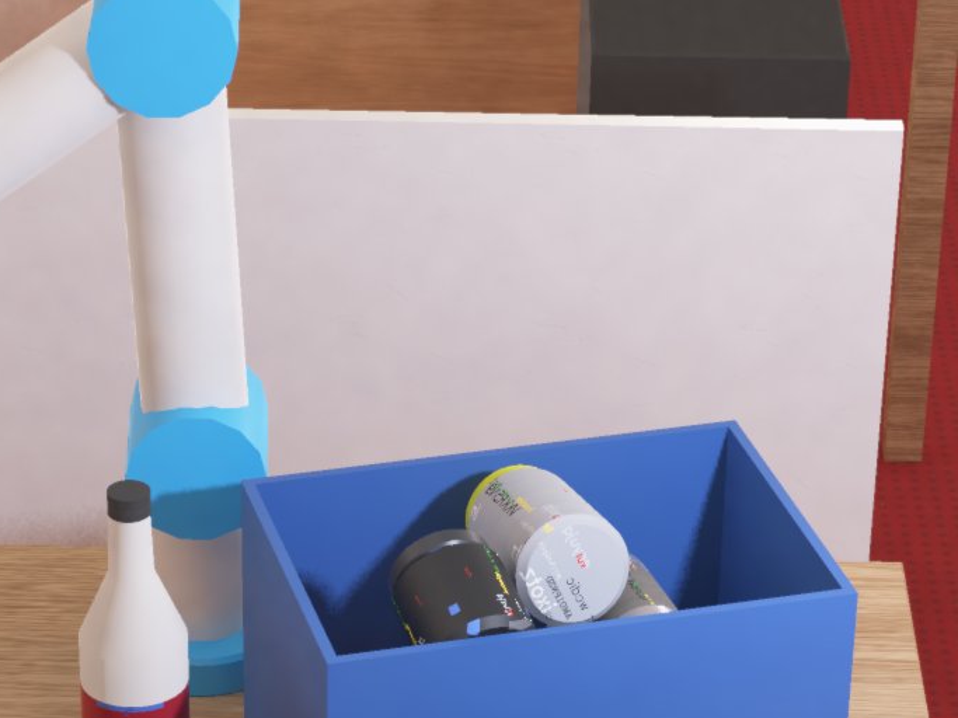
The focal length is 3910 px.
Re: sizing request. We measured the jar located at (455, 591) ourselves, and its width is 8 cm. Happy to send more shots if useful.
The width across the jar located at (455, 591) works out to 8 cm.
